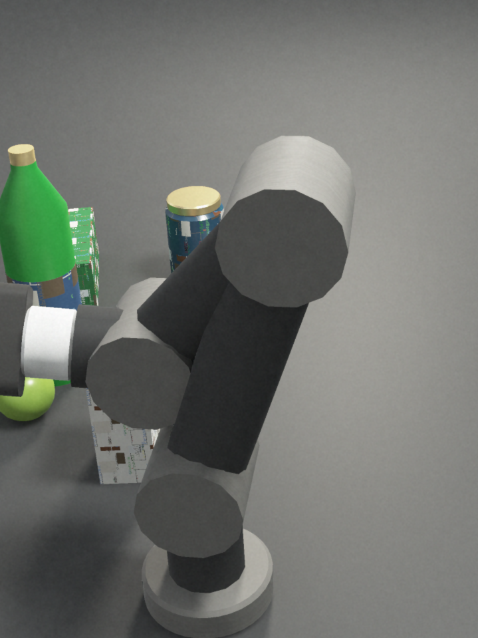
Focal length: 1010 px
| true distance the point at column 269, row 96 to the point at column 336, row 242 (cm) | 162.2 |
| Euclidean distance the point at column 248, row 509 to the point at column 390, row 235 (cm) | 69.3 |
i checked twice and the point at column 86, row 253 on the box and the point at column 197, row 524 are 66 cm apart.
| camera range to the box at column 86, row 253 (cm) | 144.7 |
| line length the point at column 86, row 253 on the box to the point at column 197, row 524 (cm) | 66 |
